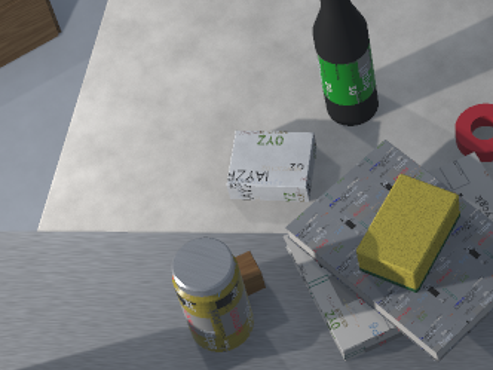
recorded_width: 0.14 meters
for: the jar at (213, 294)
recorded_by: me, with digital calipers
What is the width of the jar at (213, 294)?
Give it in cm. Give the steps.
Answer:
Physical span ≈ 14.0 cm (your figure)
So the width is 14.0 cm.
